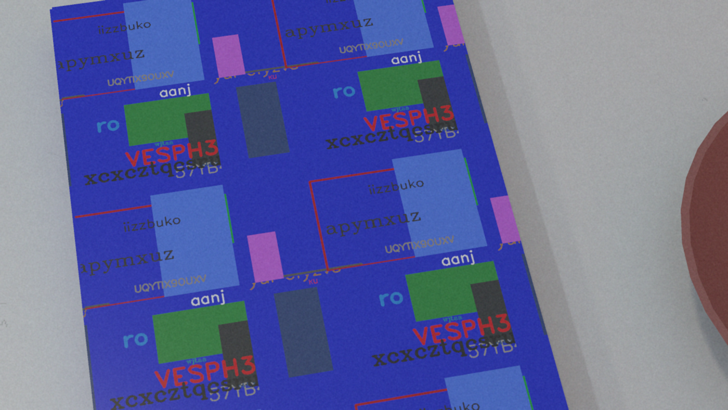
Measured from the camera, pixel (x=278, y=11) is 57 centimeters away.
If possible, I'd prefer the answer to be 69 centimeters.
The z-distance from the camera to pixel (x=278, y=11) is 57 centimeters.
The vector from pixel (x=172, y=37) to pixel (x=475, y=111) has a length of 12 centimeters.
